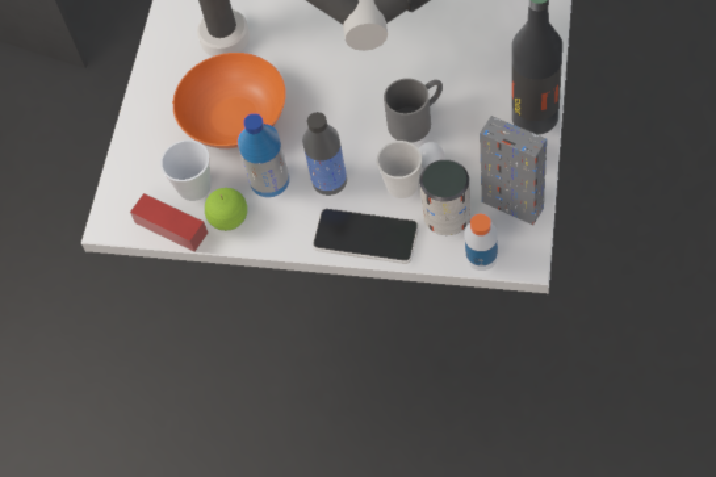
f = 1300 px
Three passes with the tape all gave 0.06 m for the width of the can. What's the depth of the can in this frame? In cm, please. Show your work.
Real span: about 6.0 cm, as given
Edge pixels: (422, 198), (469, 196)
Apparent span = sqrt((469 - 422)^2 + (198 - 196)^2) = 47 px
Depth = focal length * real span / apparent span = 1300 * 6.0 / 47 = 166.0 cm
